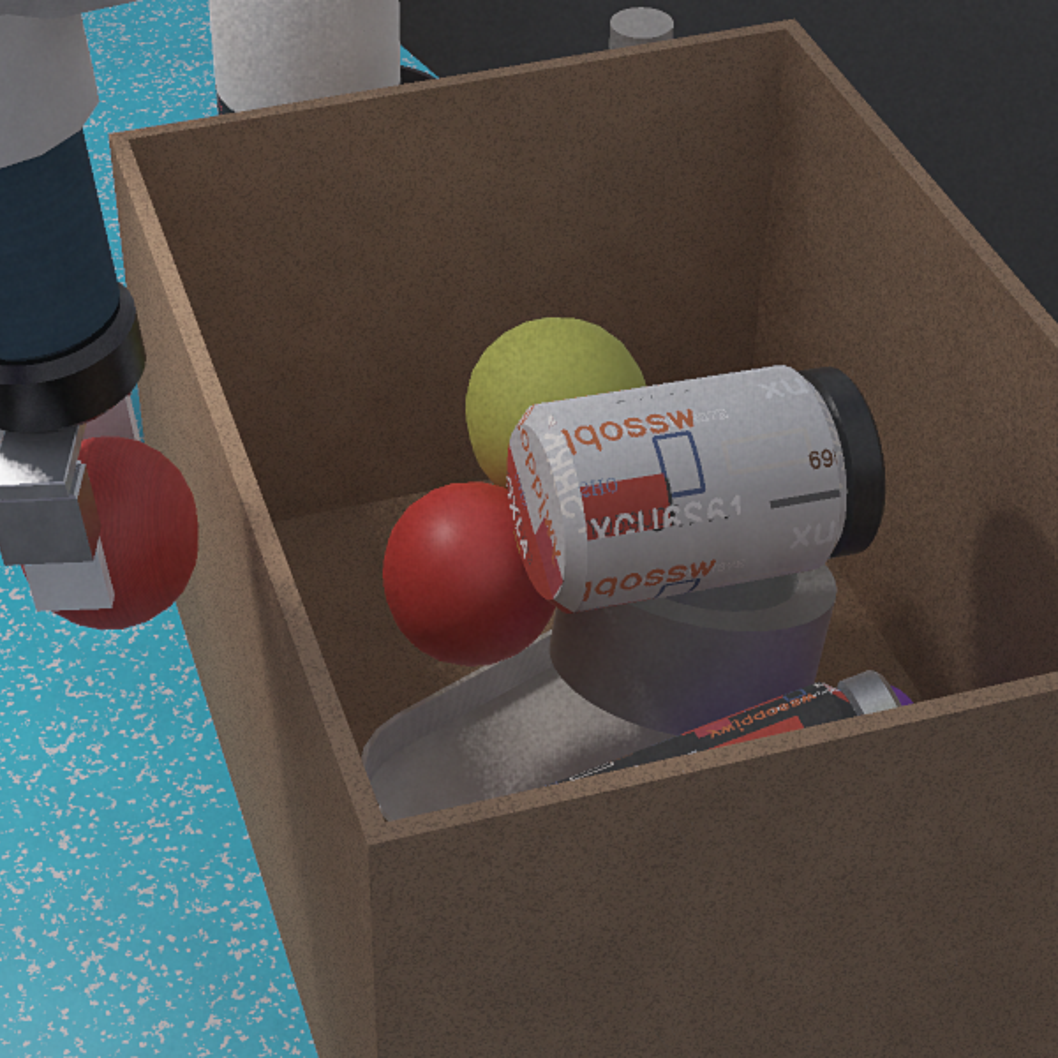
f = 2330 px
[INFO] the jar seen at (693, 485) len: 13.3 cm.
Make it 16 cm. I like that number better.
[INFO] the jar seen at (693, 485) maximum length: 13.3 cm.
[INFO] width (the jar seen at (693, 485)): 7.4 cm.
